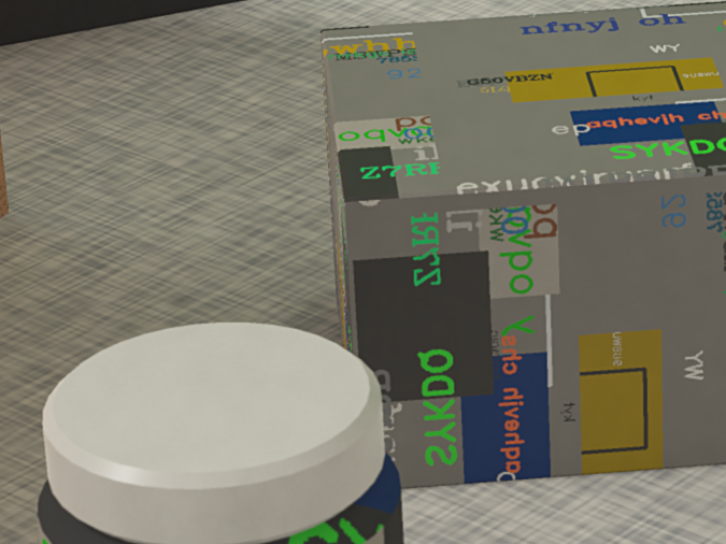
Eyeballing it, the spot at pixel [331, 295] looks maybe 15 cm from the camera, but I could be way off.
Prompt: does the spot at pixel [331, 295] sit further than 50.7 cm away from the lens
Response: Yes.

